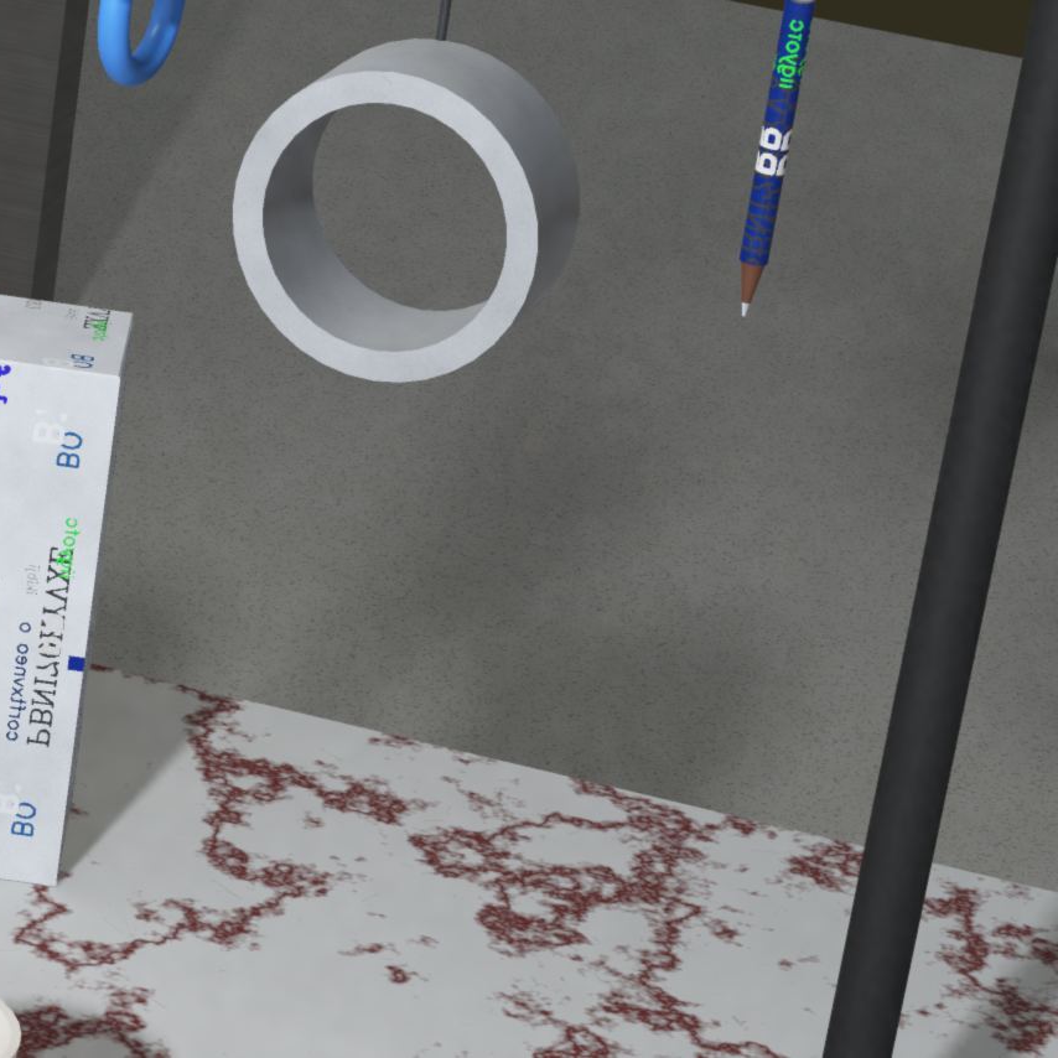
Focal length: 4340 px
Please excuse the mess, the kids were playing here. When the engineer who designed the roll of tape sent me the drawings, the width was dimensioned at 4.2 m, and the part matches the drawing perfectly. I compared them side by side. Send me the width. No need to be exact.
About 0.1 m, going by the photo. Is 4.2 m a typo?

